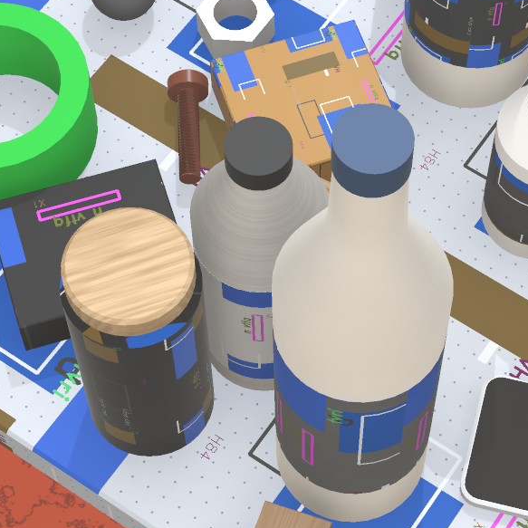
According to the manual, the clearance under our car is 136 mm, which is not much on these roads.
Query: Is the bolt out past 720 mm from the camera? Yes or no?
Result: yes
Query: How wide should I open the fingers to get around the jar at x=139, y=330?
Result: about 63 mm
